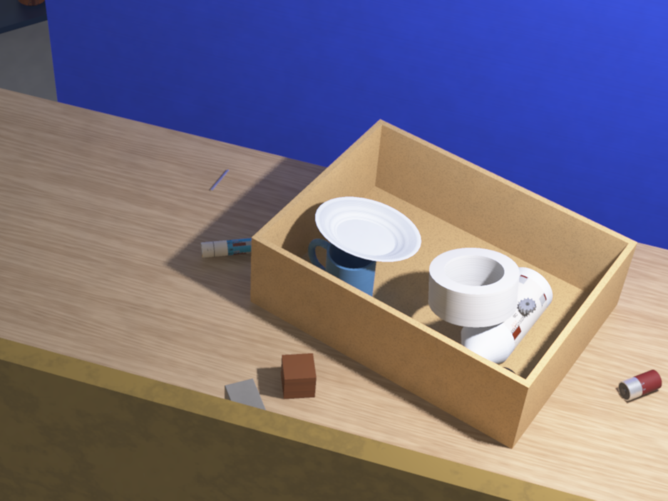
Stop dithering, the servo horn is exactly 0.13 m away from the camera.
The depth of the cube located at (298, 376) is 1.55 m.
